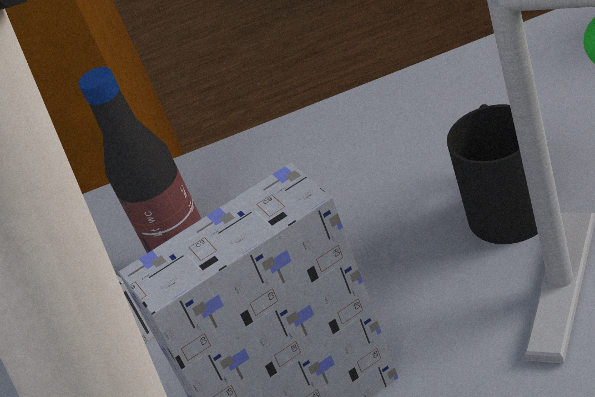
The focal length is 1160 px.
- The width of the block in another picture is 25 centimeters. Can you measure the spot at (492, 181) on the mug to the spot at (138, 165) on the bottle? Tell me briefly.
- About 30.3 centimeters, straight-line.
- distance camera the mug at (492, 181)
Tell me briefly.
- Around 96.8 centimeters.
